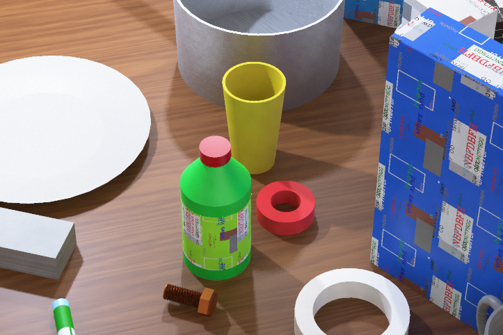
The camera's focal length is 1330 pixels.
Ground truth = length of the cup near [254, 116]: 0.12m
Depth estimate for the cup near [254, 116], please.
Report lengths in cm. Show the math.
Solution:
Physical span = 12.0 cm (as stated)
Endpoints: (251, 62), (265, 171)
Span in the image = √((265 − 251)² + (171 − 62)²) = 110 px
Distance from the camera = focal length × physical span / span in the image = 1330 × 12.0 / 110 = 145.1 cm
